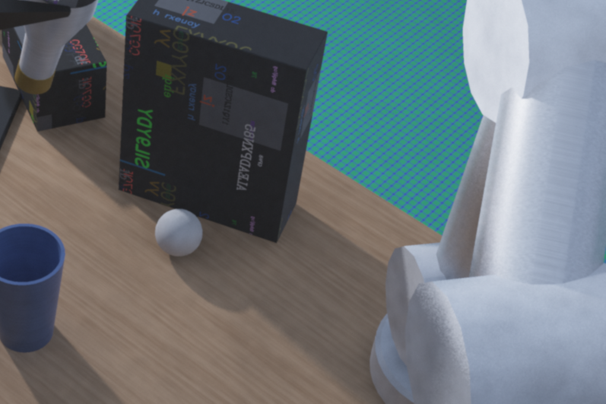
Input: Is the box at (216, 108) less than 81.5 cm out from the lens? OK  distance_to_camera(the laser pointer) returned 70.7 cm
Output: no
